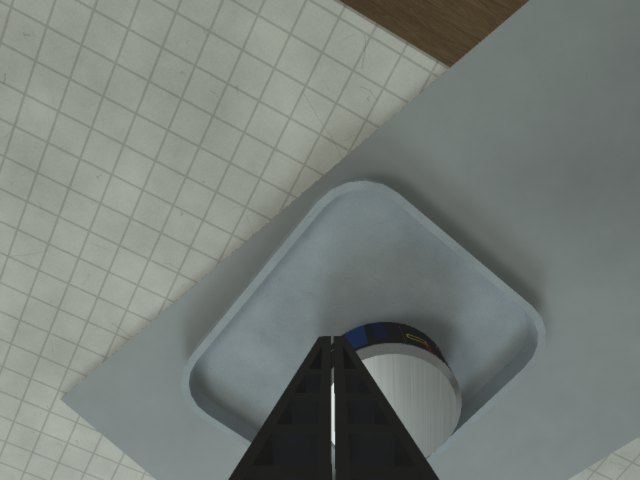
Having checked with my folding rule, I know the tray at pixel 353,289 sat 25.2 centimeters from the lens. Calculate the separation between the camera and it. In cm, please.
25.2

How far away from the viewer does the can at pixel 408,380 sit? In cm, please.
22.9

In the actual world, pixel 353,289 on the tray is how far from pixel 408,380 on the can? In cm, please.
6.1

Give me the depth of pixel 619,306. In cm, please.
26

